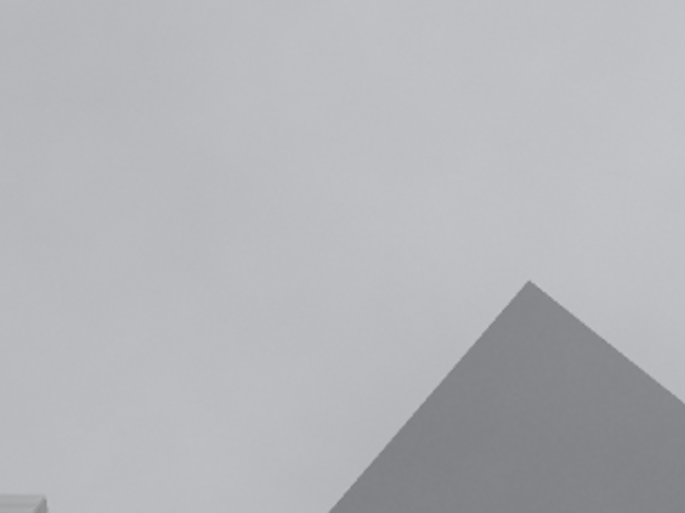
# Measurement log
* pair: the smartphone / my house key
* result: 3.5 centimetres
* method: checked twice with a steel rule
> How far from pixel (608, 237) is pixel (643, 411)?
7.4 centimetres.
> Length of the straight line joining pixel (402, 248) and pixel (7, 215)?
8.8 centimetres.
